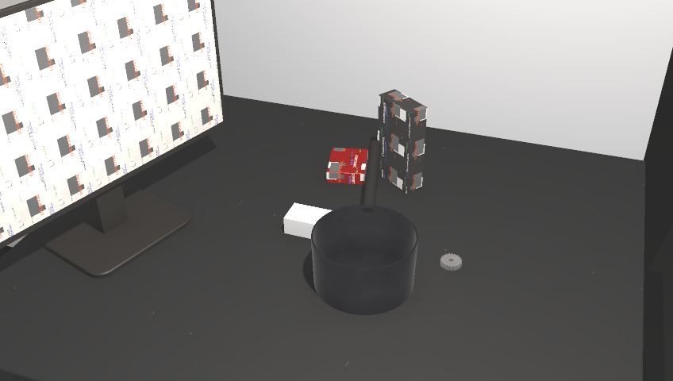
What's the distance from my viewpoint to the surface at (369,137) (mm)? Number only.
1636
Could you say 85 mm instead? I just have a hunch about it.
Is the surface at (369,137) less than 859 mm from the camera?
No
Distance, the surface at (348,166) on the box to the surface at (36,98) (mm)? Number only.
606
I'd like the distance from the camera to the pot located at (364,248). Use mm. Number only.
1303
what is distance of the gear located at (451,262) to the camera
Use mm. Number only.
1265
